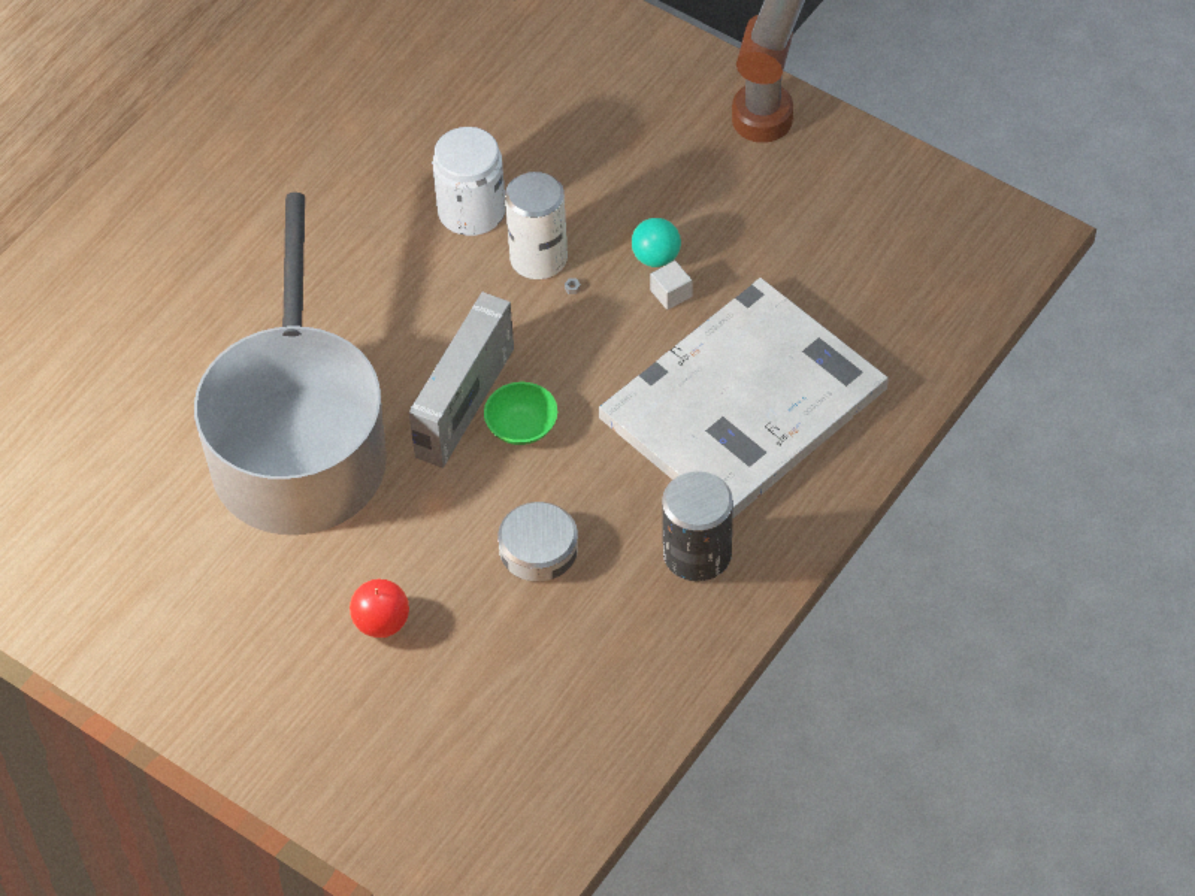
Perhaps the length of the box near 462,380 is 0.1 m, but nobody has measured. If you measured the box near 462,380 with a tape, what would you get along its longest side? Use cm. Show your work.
Depth ≈ 327.7 cm
Endpoints: (415, 457), (508, 302)
Span in the image = √((508 − 415)² + (457 − 302)²) = 181 px
Focal length ≈ 2980 px
Physical span = depth × span in the image ÷ focal length = 327.7 × 181 ÷ 2980 = 19.9 cm
